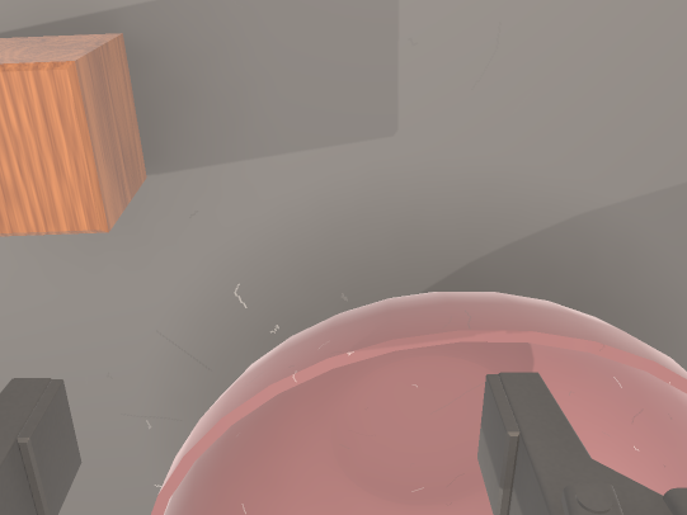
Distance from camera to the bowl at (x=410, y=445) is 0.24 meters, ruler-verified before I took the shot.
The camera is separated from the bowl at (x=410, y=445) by 0.24 meters.
